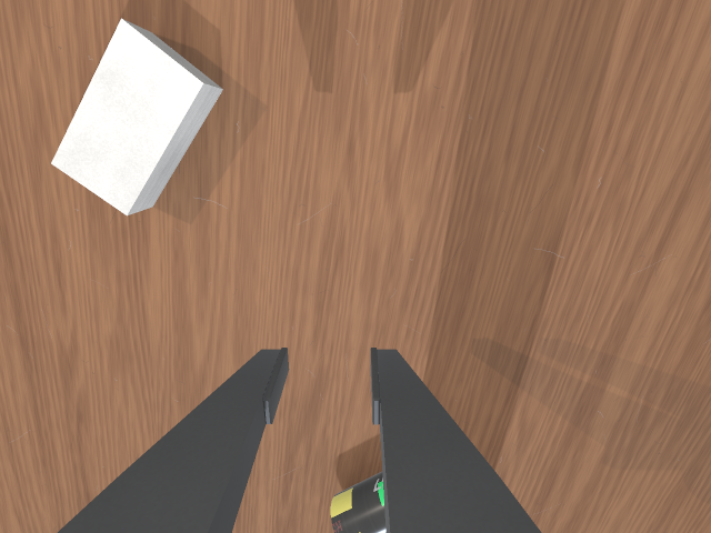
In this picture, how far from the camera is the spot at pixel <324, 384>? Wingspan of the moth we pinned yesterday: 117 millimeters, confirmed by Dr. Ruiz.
212 millimeters

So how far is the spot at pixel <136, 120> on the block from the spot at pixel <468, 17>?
138 millimeters

